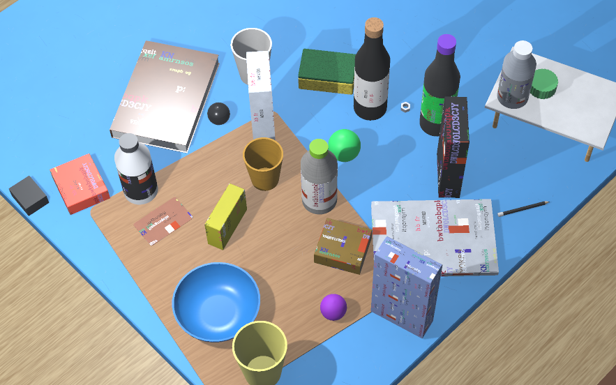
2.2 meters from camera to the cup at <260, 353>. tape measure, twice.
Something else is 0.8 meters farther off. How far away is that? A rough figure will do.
That would be 3 meters.
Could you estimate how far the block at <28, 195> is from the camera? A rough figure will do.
That's 2.4 meters.
